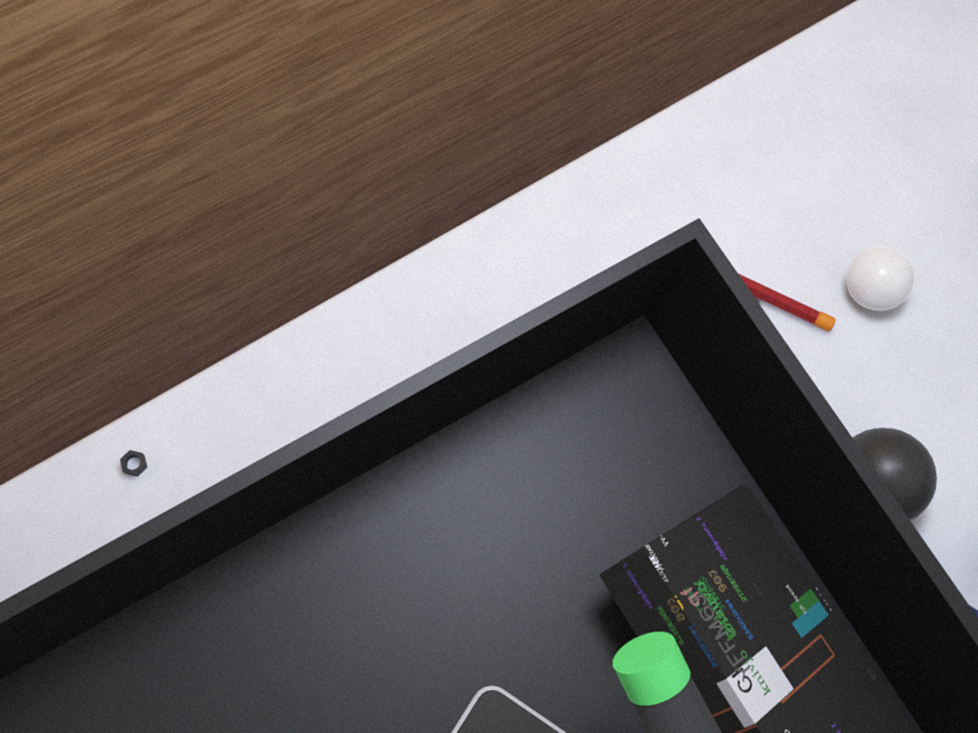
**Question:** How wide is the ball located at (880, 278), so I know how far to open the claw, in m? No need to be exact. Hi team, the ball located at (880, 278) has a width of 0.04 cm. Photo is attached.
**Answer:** 0.04 cm can't be right. It looks like about 0.04 meters.

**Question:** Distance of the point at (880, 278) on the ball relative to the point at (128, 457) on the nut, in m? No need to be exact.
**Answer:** 0.45 meters

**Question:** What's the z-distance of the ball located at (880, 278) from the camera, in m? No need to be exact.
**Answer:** 0.68 meters

